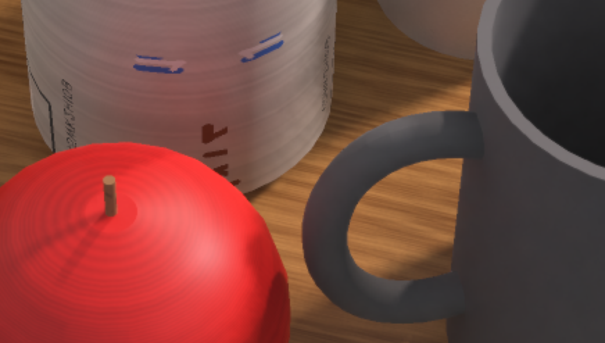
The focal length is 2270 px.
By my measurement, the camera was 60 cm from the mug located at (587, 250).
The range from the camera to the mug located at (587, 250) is 60 cm.
